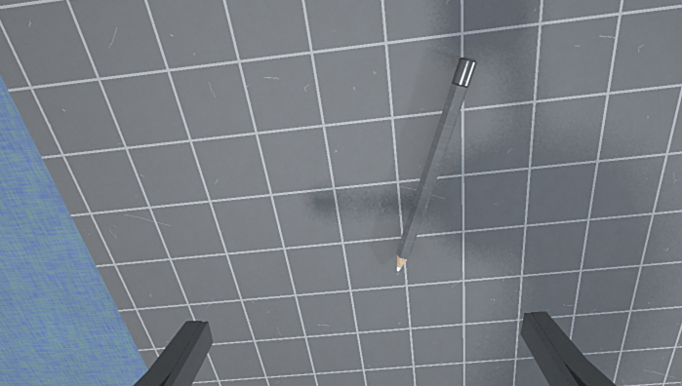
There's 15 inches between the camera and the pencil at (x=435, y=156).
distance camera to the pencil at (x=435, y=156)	15 inches
